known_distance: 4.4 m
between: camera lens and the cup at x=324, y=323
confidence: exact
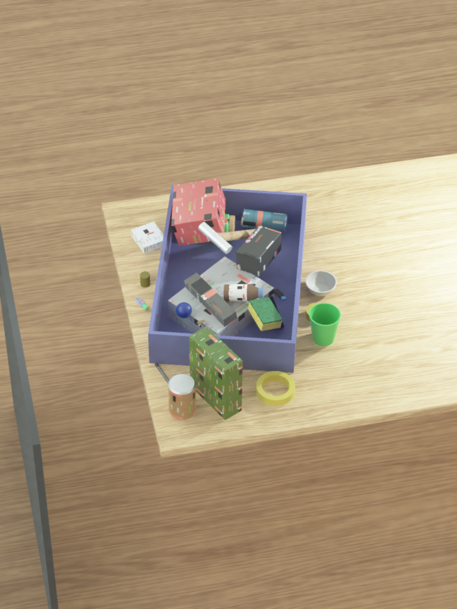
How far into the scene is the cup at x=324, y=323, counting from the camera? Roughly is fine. 4.4 m
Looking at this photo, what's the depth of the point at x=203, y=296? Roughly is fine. 4.4 m
